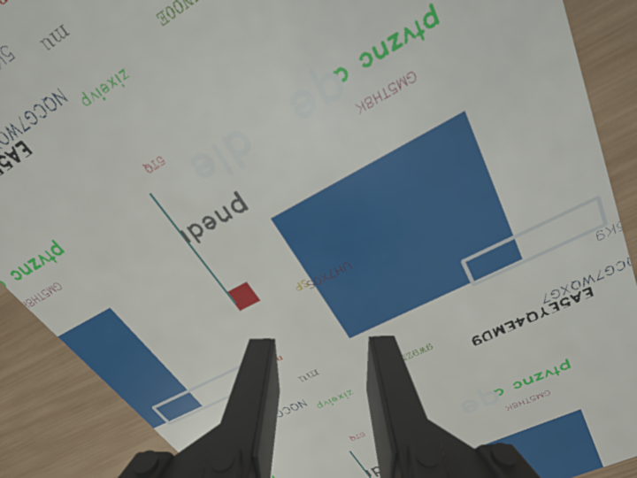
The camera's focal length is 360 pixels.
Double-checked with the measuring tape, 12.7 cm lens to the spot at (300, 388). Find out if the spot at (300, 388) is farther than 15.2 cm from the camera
no

